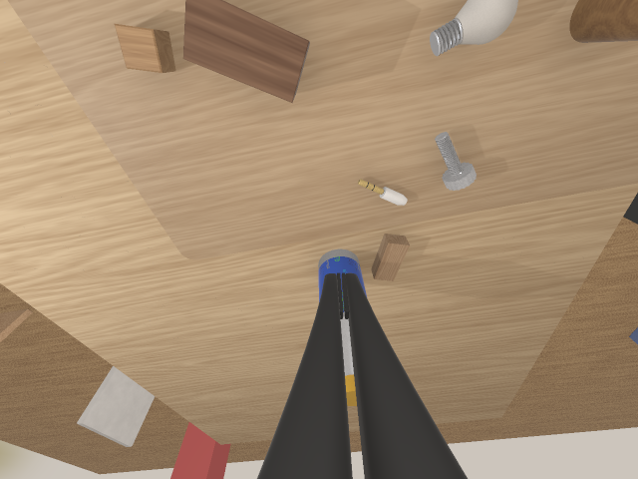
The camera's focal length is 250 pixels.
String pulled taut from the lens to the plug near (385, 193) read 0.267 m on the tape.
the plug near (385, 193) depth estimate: 0.267 m
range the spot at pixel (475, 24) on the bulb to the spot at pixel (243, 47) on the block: 0.158 m
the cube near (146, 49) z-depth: 0.181 m
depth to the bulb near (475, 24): 0.174 m
